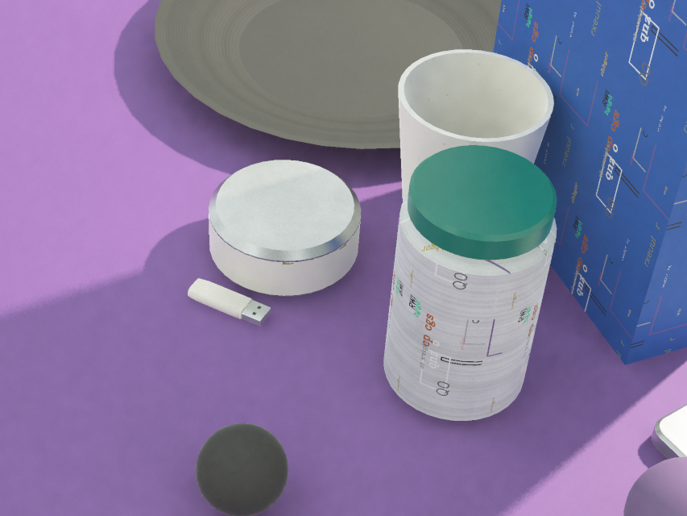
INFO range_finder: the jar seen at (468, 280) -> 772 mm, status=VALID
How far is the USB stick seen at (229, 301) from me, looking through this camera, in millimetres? 930 mm
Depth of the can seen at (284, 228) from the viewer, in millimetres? 936 mm
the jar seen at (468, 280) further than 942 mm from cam no
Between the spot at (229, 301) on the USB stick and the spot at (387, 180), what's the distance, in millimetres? 201 mm
